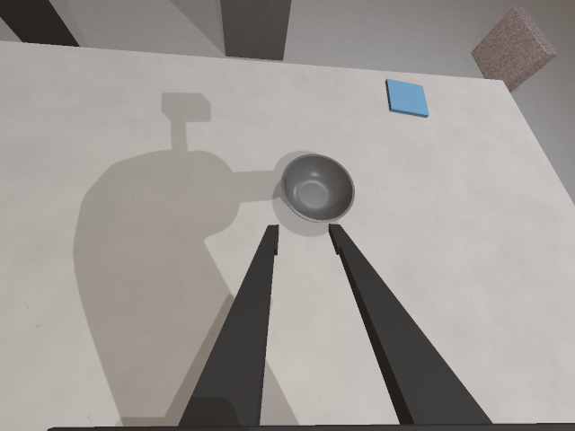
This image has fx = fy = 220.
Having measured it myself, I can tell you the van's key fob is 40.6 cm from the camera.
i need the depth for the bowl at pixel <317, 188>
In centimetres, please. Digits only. 29.6
